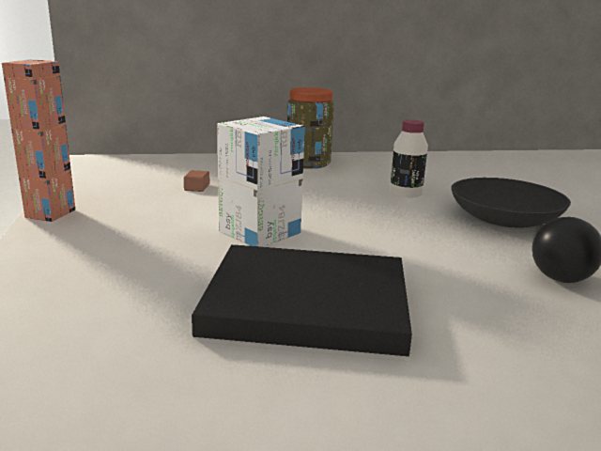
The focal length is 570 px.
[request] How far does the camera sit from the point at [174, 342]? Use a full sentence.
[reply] The point at [174, 342] sits 45.9 cm from the camera.
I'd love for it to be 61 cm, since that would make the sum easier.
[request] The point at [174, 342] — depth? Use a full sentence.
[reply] The scene depth at the point at [174, 342] is 45.9 cm.
